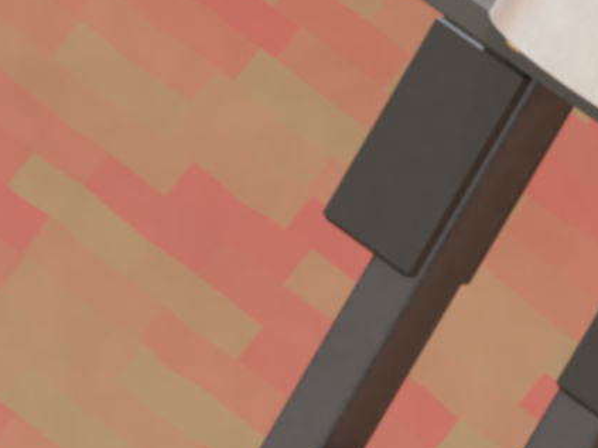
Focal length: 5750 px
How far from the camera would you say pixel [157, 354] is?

roughly 85.4 inches

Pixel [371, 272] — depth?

roughly 41.5 inches

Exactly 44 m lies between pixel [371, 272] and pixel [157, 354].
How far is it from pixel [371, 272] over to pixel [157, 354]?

44 m can't be right. It looks like about 44 inches.

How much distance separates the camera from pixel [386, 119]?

roughly 41.4 inches

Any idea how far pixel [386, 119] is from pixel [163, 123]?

roughly 44.8 inches

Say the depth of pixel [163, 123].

roughly 86.1 inches

